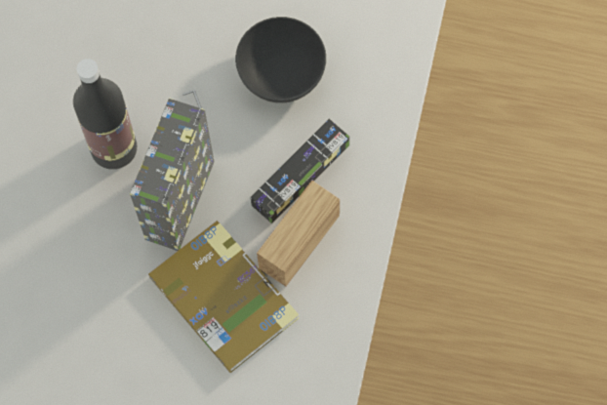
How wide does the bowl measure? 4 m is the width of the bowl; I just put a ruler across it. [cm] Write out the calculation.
4 m can't be right, so I'll go by the picture.
Depth ≈ 265.0 cm
Endpoints: (249, 28), (311, 90)
Size in the image = √((311 − 249)² + (90 − 28)²) = 88 px
Focal length ≈ 1640 px
True size = depth × size in the image / focal length = 265.0 × 88 / 1640 = 14.2 cm
